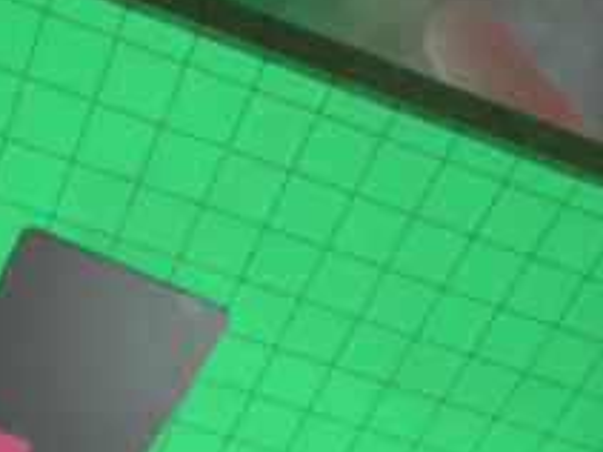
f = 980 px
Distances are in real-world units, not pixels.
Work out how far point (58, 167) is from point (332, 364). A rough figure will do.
About 8cm, straight-line.
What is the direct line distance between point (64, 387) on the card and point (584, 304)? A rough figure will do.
Around 13cm.
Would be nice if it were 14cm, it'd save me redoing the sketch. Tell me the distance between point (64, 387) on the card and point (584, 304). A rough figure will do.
Somewhere around 13cm.
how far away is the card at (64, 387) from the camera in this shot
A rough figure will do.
Somewhere near 24cm.
